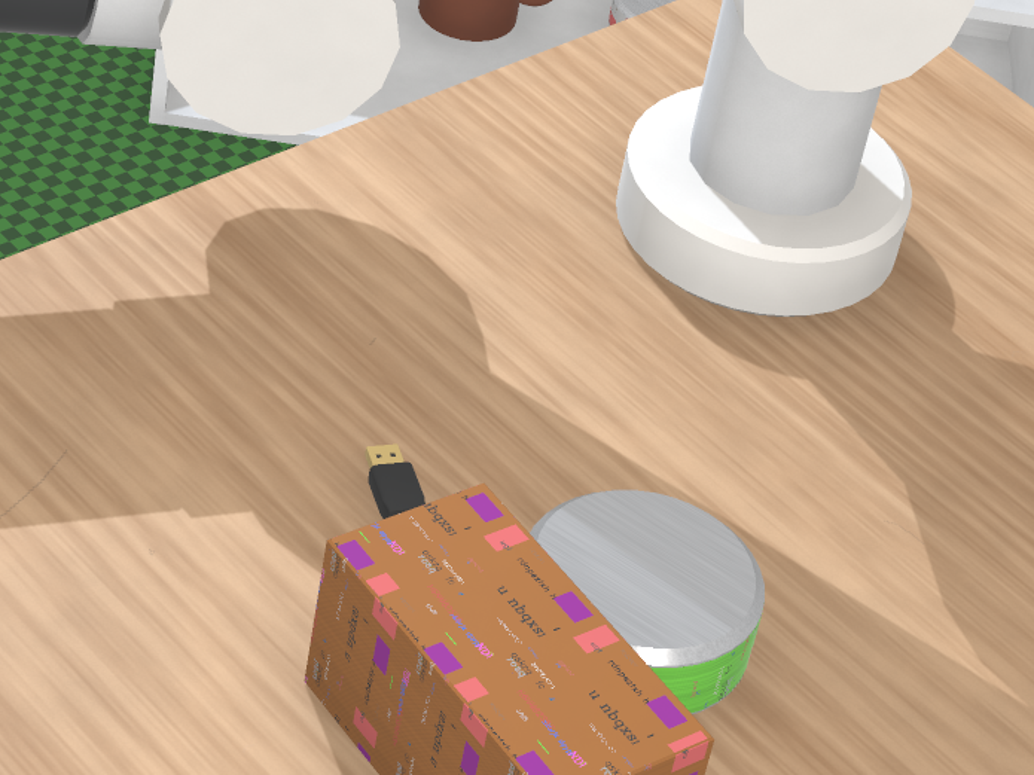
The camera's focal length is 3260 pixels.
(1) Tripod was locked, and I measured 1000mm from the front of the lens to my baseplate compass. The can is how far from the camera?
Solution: The camera is 1114mm from the can.
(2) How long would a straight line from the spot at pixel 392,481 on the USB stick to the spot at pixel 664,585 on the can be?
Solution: Roughly 116mm in a straight line.
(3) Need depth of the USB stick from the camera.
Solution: Roughly 1171mm from the viewpoint.
